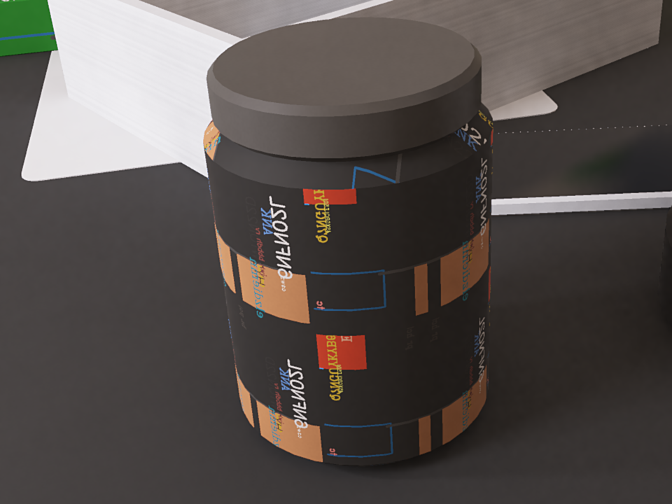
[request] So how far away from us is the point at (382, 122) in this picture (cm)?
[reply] 23.6 centimetres.
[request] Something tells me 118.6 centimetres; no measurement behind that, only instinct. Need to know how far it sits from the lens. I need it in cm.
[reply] 23.6 centimetres.
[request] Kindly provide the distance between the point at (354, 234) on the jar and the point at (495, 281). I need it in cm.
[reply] 14.4 centimetres.
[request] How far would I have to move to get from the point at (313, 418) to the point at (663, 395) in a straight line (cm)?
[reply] 11.6 centimetres.
